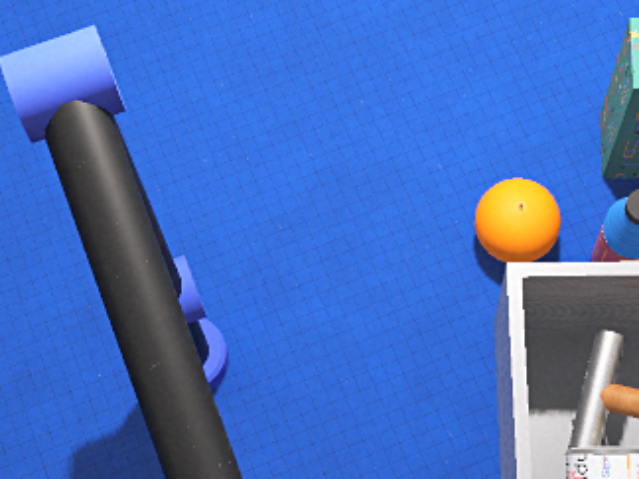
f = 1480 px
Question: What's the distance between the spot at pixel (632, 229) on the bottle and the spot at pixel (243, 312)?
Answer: About 38.2 cm.

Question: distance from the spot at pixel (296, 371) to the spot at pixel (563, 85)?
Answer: About 40 cm.

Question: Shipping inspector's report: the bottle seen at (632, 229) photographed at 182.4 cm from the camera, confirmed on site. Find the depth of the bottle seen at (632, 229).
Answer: 182.4 cm.

